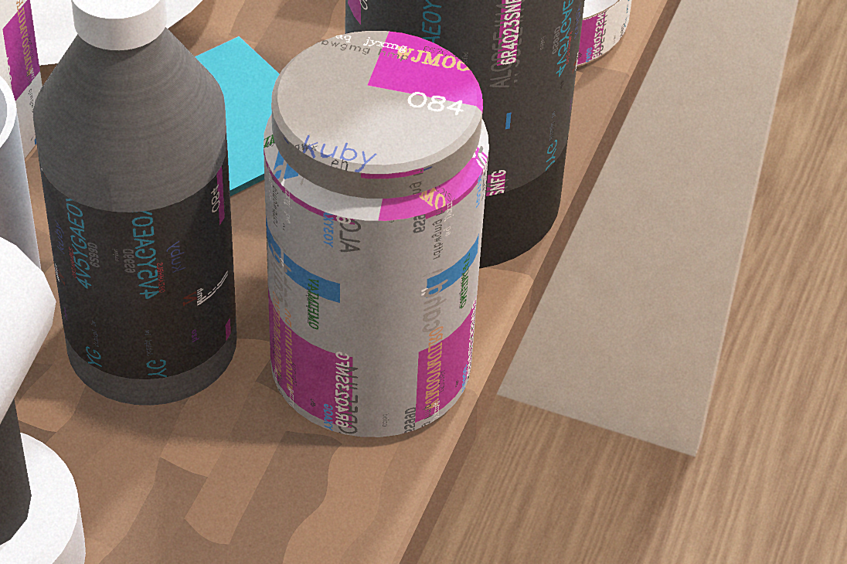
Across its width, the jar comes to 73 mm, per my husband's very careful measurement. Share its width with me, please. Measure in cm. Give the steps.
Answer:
Actual size: about 7.3 cm (as stated)
No estimate is needed, so the answer is 7.3 cm.
